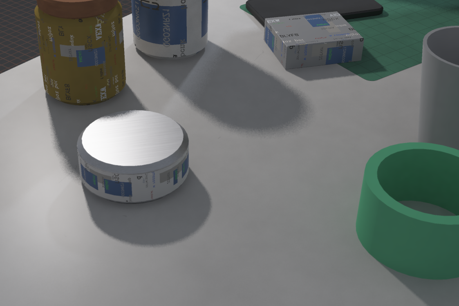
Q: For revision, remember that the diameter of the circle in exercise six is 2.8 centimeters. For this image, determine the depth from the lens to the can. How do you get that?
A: Physical span ≈ 8.2 cm
Edges: (78, 157), (188, 157)
Span in the image = 188 - 78 = 110 px
Focal length ≈ 730 px
Distance from the camera = focal length × physical span / span in the image = 730 × 8.2 / 110 = 54.4 cm
